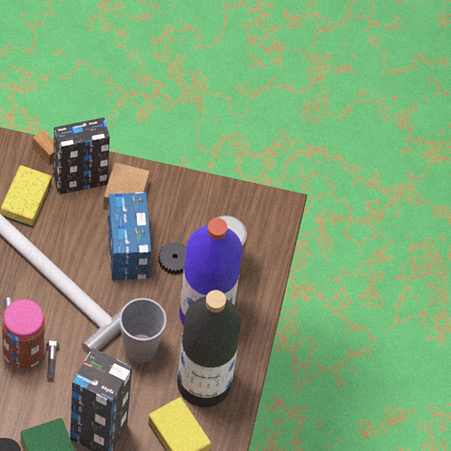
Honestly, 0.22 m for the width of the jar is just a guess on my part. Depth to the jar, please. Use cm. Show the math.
Real span ≈ 6.6 cm
Edges: (2, 333), (44, 333)
Span in the image = 44 − 2 = 42 px
Focal length ≈ 2770 px
Depth = focal length × real span ÷ span in the image = 2770 × 6.6 ÷ 42 = 435.3 cm
